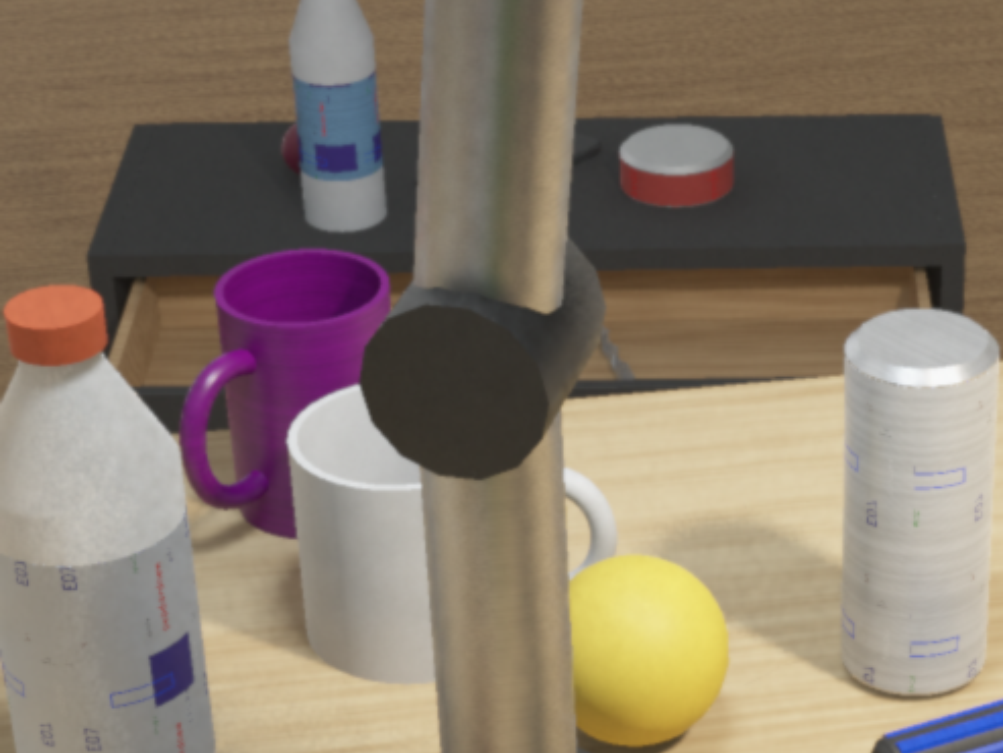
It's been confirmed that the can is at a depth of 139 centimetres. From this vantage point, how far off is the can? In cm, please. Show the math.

Distance from the camera = 139.0 cm, as given
So the depth is 139.0 cm.
